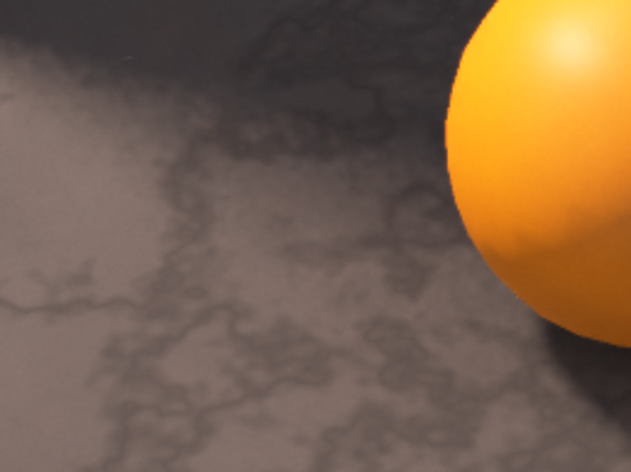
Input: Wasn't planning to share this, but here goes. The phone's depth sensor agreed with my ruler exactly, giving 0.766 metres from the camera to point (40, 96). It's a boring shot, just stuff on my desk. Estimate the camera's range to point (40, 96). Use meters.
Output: 0.766 metres
